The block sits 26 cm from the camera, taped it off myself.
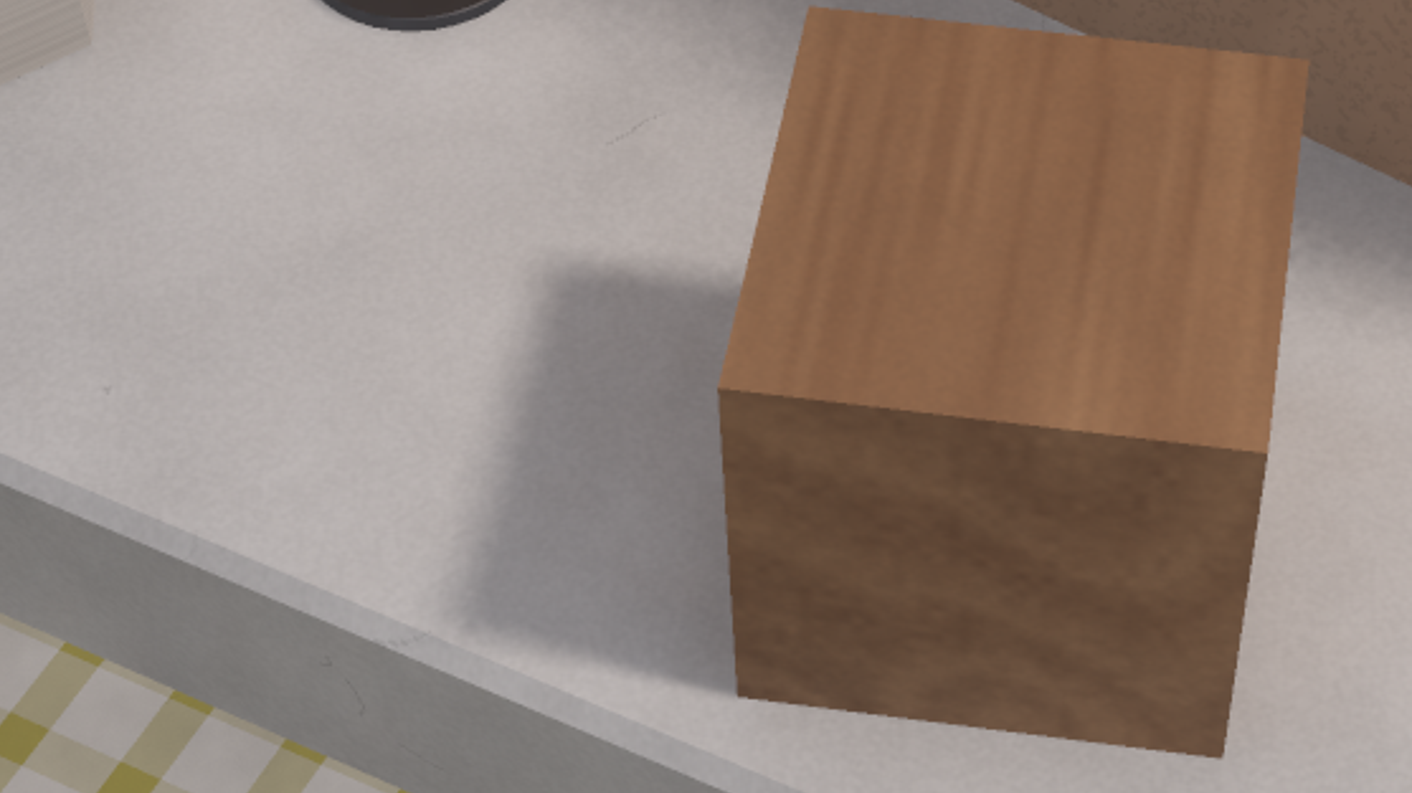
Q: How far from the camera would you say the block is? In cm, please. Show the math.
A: Distance from the camera ≈ 26.0 cm (given)
No estimate is needed, so the answer is 26.0 cm.
